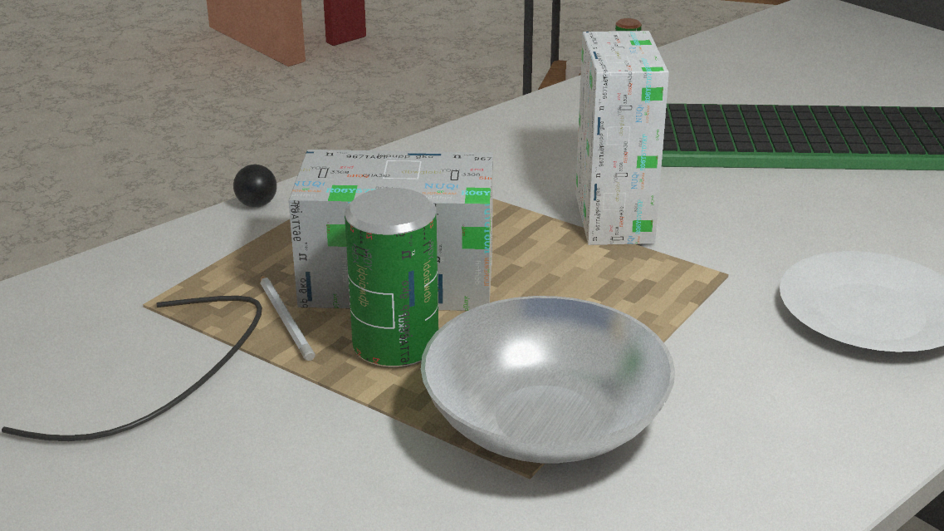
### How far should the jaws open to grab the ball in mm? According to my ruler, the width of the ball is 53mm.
53mm

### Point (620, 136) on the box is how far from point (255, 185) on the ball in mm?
It comes to 463mm.

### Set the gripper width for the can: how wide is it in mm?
87mm wide.

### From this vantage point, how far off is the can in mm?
The depth is 1211mm.

